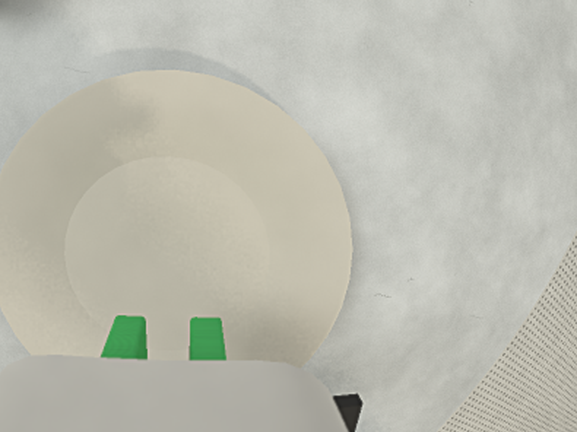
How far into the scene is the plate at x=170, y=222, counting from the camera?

Around 209mm

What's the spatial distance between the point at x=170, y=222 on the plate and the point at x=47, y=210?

Around 67mm

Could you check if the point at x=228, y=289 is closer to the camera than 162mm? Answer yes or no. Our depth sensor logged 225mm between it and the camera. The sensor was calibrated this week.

No

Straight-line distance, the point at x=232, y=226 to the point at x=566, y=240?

Around 263mm

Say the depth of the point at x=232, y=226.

Around 217mm

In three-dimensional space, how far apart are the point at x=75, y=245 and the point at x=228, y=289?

Around 89mm

